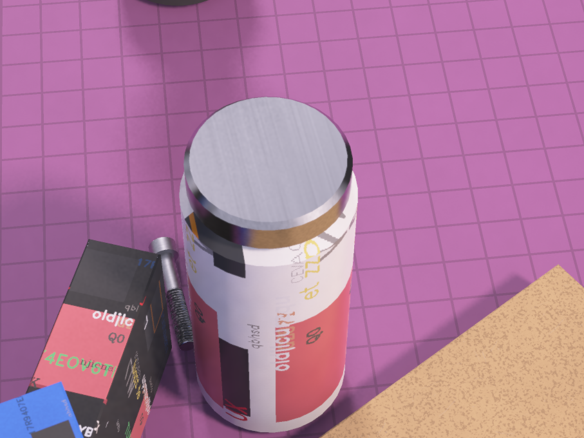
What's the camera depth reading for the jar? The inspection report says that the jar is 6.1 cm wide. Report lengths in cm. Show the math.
Actual span ≈ 6.1 cm (from the question)
Endpoints: (186, 264), (352, 264)
Apparent span = 352 - 186 = 166 px
Focal length ≈ 1430 px
Distance from the camera = focal length * actual span / apparent span = 1430 * 6.1 / 166 = 52.5 cm
